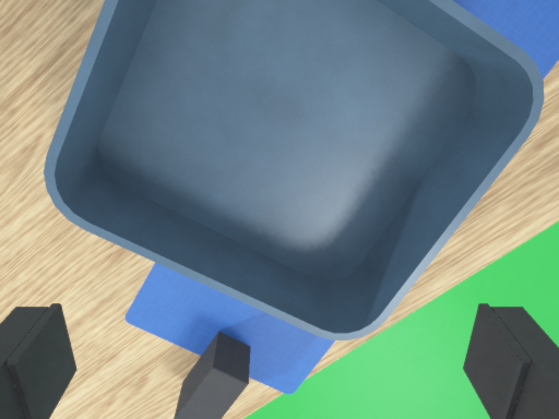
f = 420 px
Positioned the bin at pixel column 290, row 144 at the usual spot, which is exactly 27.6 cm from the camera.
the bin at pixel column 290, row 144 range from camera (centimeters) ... 27.6
